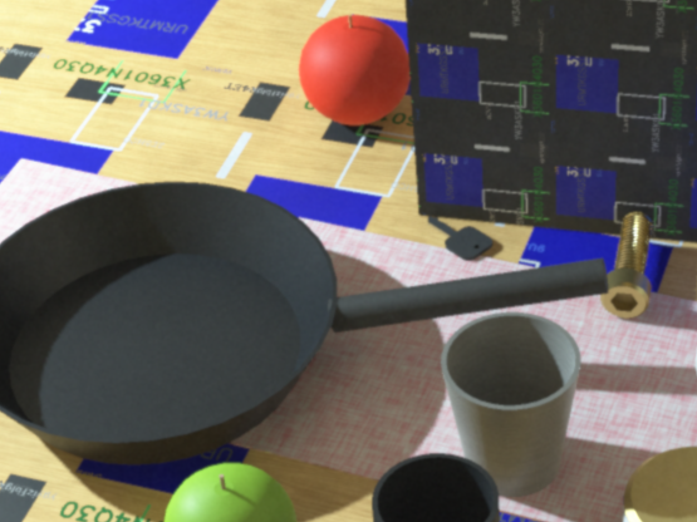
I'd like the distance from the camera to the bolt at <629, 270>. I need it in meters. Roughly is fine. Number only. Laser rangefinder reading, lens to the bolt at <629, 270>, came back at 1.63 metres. 1.63
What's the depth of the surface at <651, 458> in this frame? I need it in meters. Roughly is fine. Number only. 1.47
